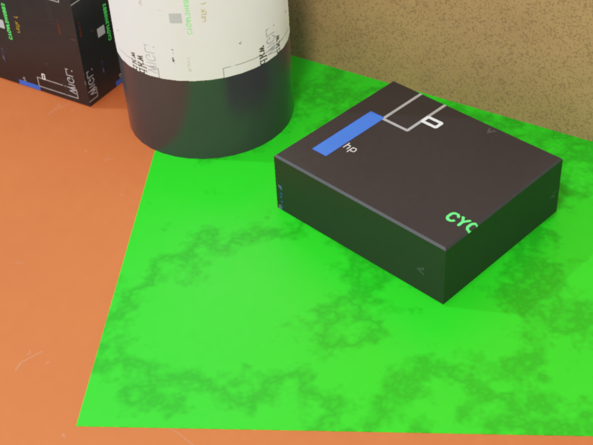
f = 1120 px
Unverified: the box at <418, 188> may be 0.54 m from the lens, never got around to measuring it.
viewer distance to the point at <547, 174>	0.43 m
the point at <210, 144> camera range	0.48 m
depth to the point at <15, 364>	0.4 m
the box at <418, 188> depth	0.42 m
